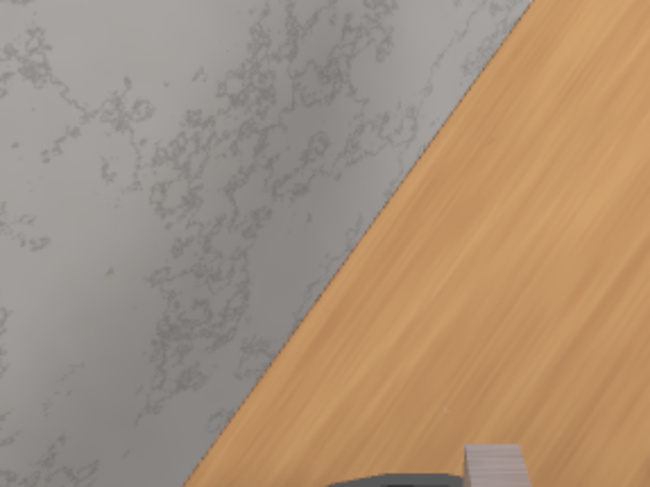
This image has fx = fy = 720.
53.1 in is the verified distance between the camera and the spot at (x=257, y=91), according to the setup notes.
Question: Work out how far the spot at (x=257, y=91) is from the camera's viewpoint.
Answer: 53.1 in

